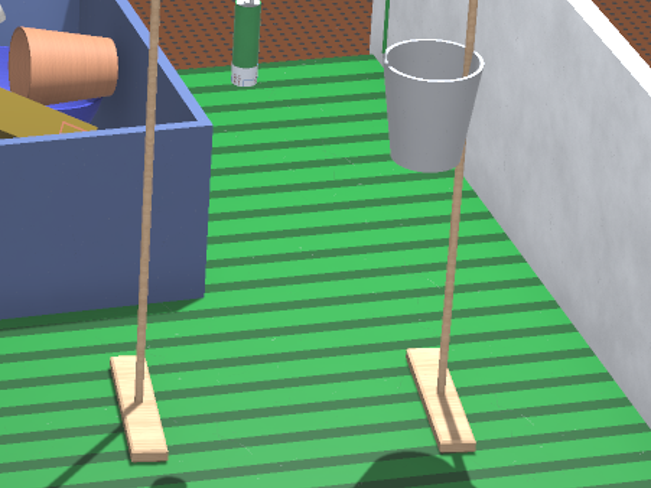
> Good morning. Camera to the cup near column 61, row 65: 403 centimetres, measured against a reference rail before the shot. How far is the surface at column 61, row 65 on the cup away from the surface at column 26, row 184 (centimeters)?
26
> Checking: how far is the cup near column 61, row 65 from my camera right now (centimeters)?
403
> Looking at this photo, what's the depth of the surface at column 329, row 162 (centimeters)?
421
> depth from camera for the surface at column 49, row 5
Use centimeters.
422
